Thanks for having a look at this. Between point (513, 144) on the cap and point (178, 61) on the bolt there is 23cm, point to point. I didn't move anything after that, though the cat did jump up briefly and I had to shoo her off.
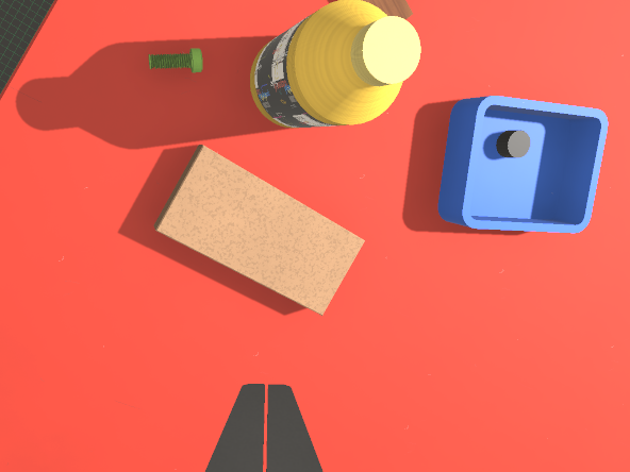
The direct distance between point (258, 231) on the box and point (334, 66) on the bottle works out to 12cm.
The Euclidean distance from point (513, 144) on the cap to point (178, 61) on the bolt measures 23cm.
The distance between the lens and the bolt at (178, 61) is 28.5cm.
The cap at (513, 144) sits 36.9cm from the camera.
